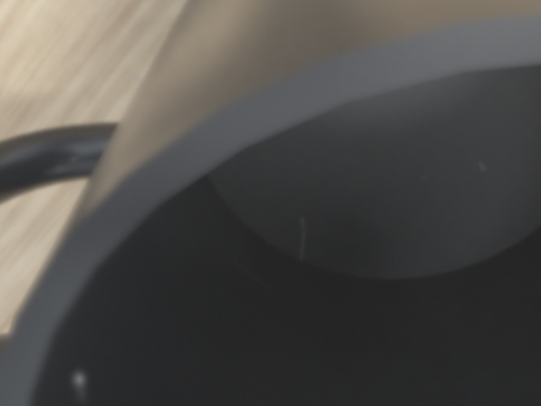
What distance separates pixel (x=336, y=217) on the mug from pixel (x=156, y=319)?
Roughly 59 mm.

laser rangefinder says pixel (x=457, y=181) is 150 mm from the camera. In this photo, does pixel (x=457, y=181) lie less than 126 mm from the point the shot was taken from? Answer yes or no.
No.

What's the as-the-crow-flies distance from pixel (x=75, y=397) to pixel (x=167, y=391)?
Roughly 27 mm.

